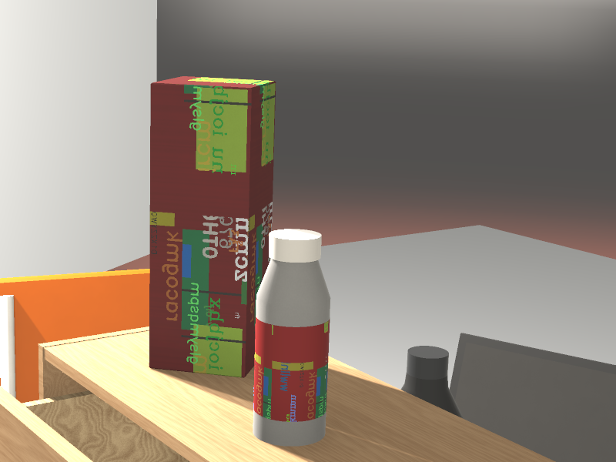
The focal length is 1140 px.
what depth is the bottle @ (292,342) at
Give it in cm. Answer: 64.1
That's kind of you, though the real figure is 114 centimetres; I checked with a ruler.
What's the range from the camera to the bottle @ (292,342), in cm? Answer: 114
